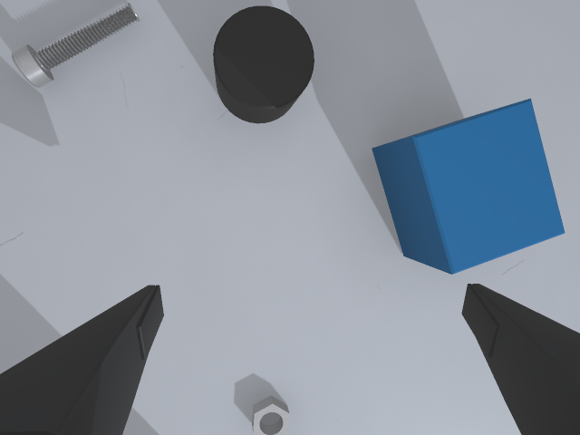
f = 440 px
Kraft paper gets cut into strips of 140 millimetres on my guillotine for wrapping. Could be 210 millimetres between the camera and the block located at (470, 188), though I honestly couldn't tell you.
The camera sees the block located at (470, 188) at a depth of 162 millimetres.
